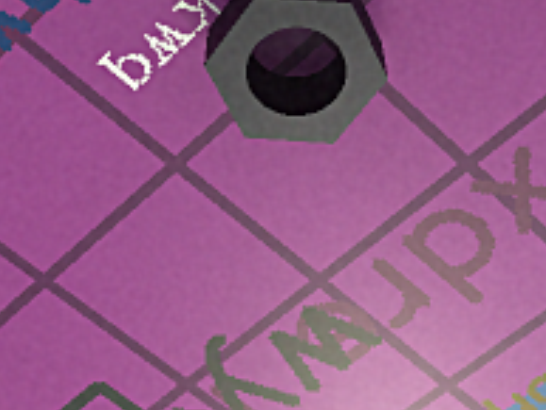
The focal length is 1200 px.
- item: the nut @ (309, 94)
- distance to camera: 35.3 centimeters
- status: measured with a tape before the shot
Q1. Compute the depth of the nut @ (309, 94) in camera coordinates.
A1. 35.3 centimeters

